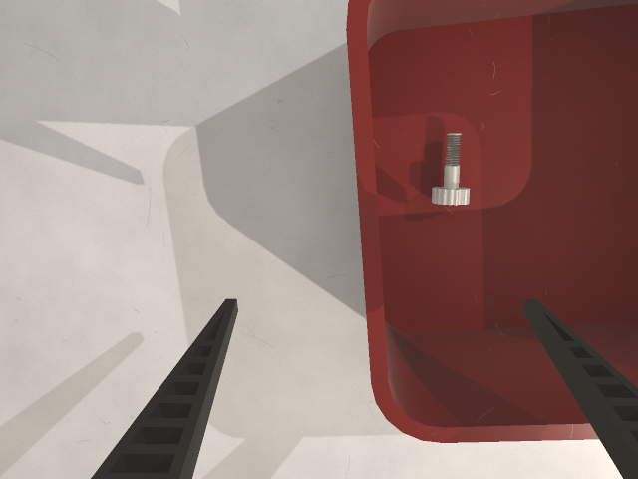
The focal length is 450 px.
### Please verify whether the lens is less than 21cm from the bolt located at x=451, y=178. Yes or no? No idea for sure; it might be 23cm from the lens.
Yes.

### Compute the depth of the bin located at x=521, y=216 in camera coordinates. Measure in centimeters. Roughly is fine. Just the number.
18

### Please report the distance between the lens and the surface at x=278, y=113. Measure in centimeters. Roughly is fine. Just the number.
19

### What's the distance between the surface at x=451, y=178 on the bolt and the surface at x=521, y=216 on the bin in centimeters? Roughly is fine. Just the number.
4

